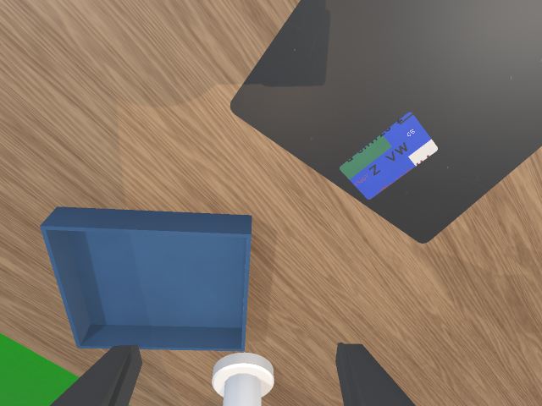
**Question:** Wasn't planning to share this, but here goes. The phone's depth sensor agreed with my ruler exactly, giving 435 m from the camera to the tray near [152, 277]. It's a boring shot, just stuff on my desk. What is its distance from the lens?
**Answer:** About 435 mm, going by the photo. Is 435 m a typo?

